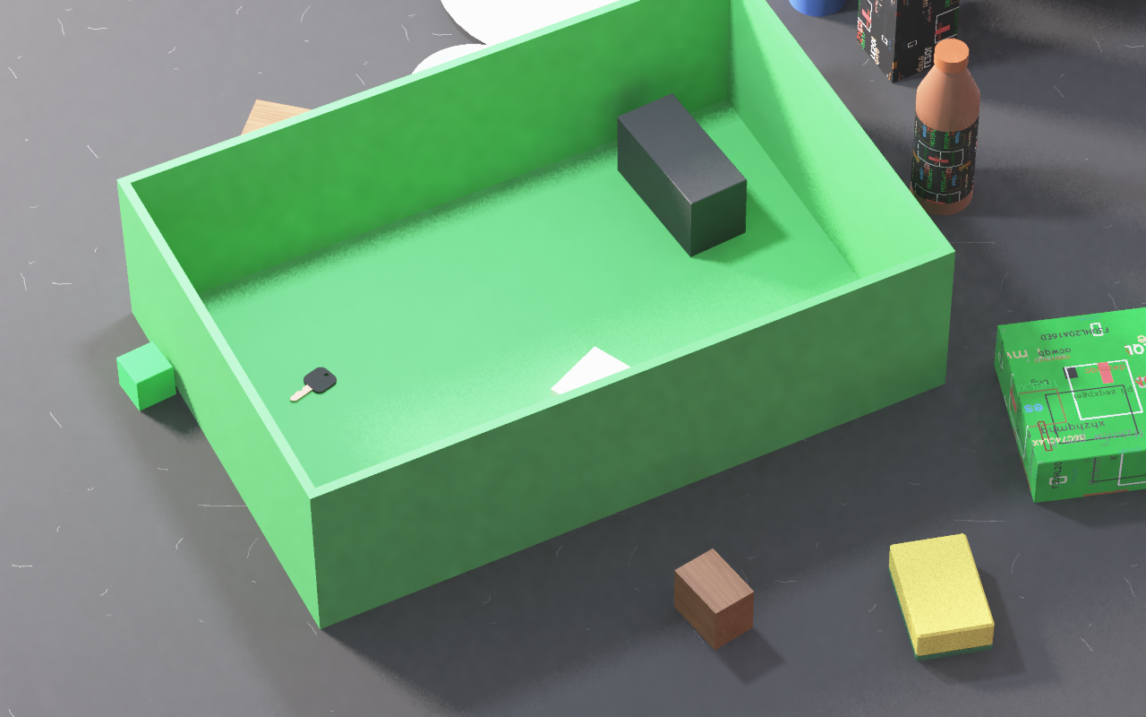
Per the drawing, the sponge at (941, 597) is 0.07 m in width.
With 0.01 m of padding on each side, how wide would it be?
That would be 0.09 m.

